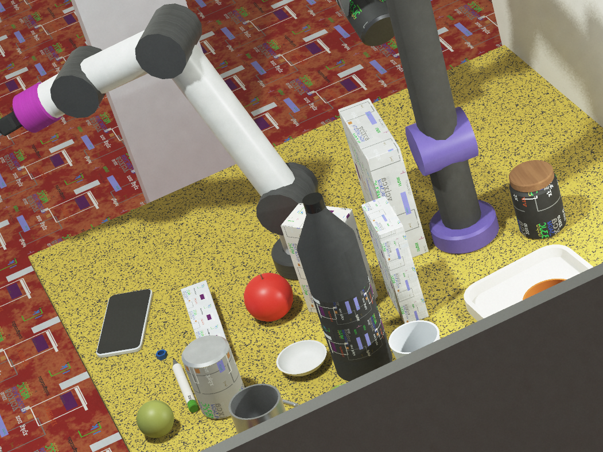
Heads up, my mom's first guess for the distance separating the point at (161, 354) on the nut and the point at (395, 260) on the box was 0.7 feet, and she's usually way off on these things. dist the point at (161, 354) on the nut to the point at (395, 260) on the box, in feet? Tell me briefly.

My estimate is 1.4 feet.

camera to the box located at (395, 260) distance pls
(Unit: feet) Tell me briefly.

9.6 feet or so.

